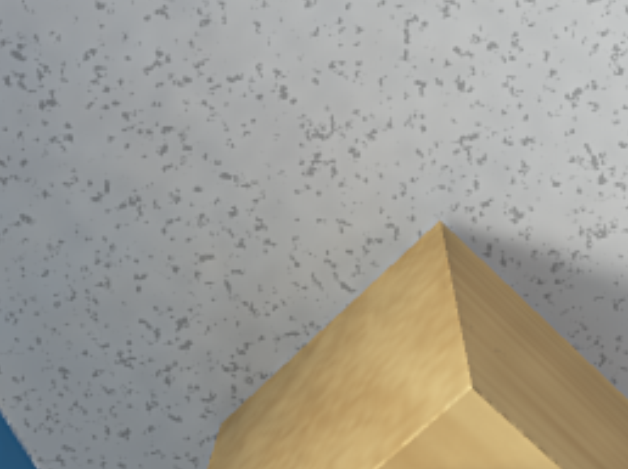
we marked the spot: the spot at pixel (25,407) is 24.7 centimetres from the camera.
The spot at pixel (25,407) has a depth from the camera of 24.7 centimetres.
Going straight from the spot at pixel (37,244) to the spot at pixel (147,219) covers 2.8 centimetres.
